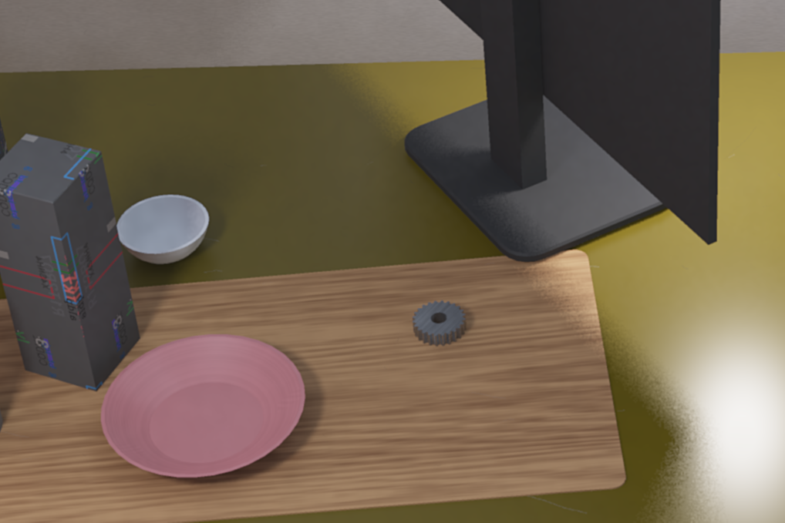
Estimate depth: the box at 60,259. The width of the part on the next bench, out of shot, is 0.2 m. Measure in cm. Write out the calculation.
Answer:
Actual size ≈ 9.8 cm
Endpoints: (1, 274), (121, 249)
Size in pixels = sqrt((121 - 1)^2 + (274 - 249)^2) = 123 px
Focal length ≈ 2130 px
Distance = focal length * actual size / size in pixels = 2130 * 9.8 / 123 = 169.7 cm
